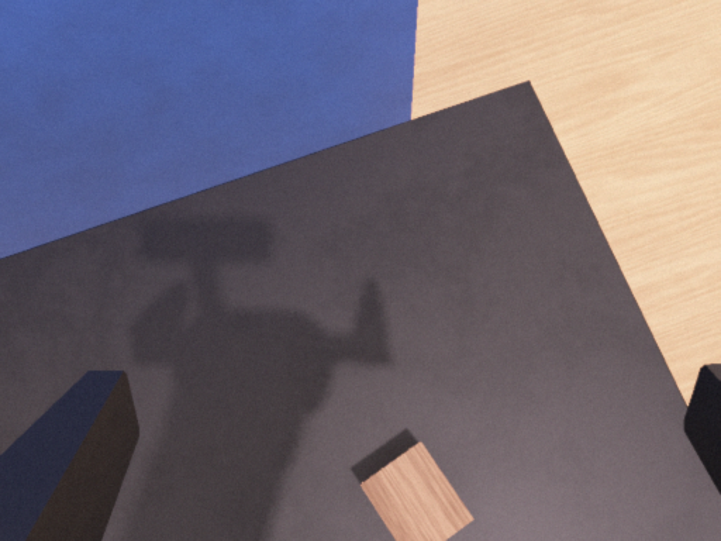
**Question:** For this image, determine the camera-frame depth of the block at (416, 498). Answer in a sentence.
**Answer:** The range from the camera to the block at (416, 498) is 0.383 meters.

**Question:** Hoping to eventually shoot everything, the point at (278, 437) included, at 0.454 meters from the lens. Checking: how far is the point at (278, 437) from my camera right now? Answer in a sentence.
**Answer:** The range from the camera to the point at (278, 437) is 0.433 meters.

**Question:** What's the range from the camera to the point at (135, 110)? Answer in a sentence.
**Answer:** The depth of the point at (135, 110) is 0.779 meters.

